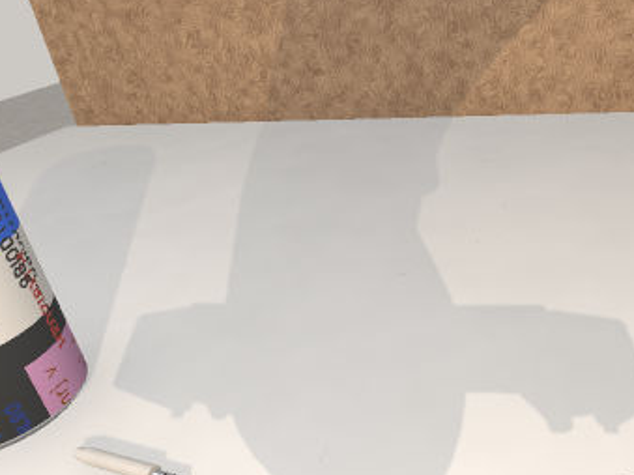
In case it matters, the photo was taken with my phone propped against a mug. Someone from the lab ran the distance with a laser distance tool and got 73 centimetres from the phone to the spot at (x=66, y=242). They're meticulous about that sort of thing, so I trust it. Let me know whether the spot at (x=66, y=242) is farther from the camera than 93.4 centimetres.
No.
